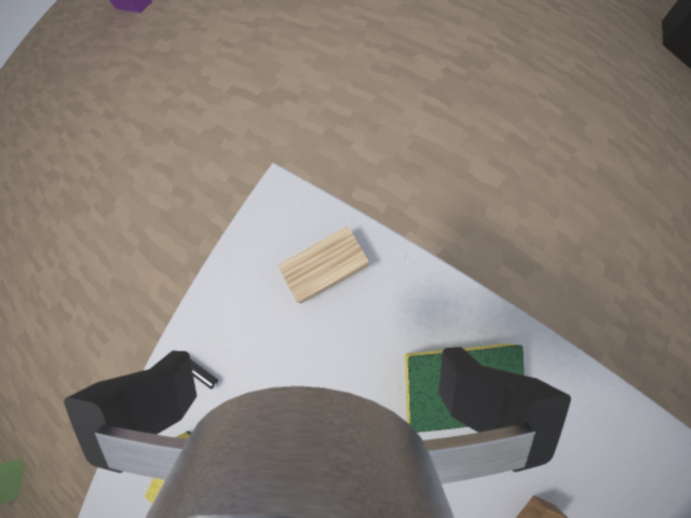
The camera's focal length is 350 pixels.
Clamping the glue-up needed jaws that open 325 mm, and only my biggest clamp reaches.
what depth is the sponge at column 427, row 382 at 289 mm
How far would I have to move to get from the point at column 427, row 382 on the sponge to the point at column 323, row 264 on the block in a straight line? 146 mm
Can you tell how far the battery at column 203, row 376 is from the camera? 328 mm
